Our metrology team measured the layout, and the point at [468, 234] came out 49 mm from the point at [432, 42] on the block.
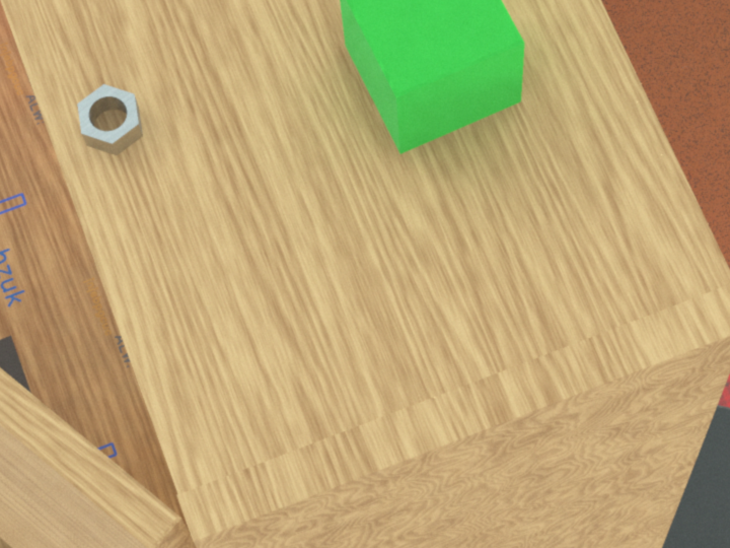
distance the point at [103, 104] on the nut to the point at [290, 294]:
68 mm
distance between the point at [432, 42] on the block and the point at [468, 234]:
49 mm
